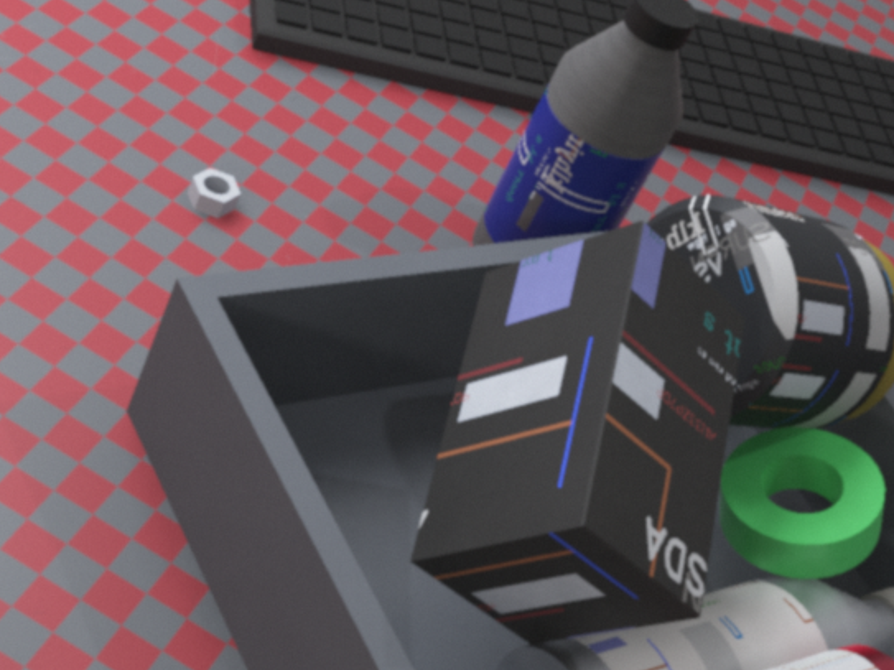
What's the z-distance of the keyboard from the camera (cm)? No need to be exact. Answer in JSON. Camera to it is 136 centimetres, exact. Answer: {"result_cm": 136}
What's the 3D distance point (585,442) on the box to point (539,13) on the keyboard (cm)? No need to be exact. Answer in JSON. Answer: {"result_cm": 65}
